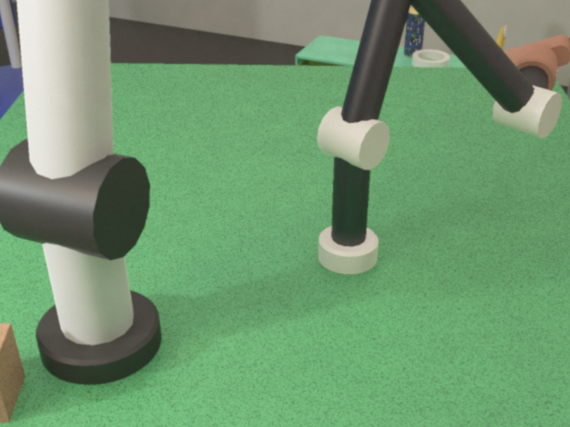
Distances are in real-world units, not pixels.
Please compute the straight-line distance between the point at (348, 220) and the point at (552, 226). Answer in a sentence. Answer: Going straight from the point at (348, 220) to the point at (552, 226) covers 316 millimeters.
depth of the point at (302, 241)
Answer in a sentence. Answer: The z-distance from the camera to the point at (302, 241) is 1034 millimeters.
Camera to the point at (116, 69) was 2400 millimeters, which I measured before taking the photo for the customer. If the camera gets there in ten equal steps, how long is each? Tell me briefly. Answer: Going by the figure you gave, it's 240 millimeters.
